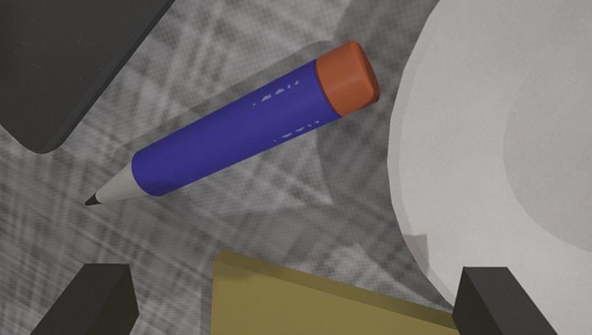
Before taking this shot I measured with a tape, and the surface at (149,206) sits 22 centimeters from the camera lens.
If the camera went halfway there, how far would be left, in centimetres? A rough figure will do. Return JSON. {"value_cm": 11}
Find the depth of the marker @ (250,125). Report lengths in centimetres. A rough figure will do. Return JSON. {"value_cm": 15}
